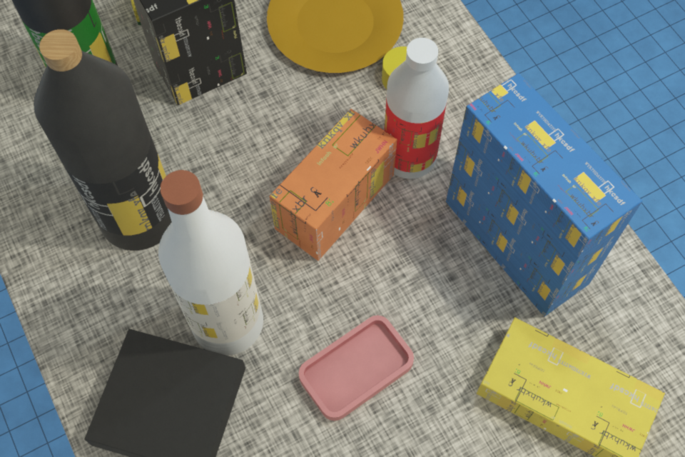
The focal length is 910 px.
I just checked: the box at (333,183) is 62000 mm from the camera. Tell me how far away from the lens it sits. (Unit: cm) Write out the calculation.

62000 mm can't be right, so I'll go by the picture.
True size ≈ 15.5 cm
Edge pixels: (286, 237), (381, 128)
Size in pixels = √((381 − 286)² + (237 − 128)²) = 145 px
Distance from the camera = focal length × true size / size in pixels = 910 × 15.5 / 145 = 97.3 cm
